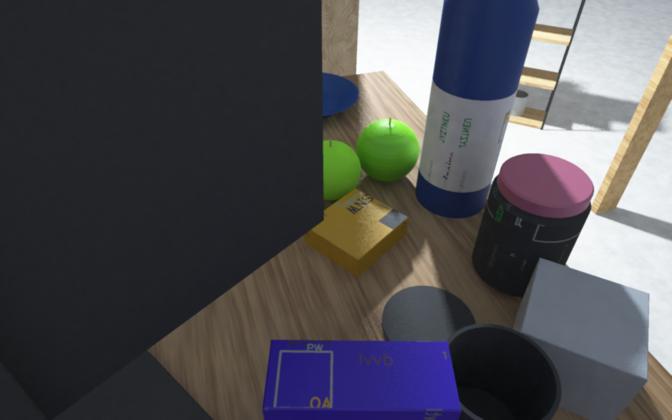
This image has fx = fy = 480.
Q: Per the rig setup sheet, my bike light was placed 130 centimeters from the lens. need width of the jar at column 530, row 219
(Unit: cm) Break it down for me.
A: Depth ≈ 44.4 cm
Endpoints: (486, 203), (574, 245)
Size in pixels = √((574 − 486)² + (245 − 203)²) = 98 px
Real size = depth × size in pixels ÷ focal length = 44.4 × 98 ÷ 480 = 9.1 cm
